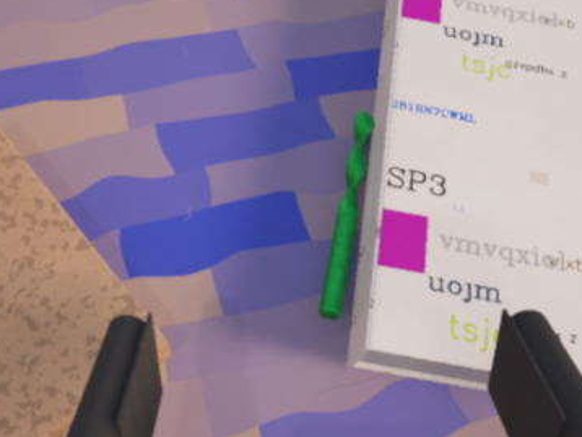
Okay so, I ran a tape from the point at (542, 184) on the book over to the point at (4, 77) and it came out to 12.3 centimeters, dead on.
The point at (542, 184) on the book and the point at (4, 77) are 12.3 centimeters apart.
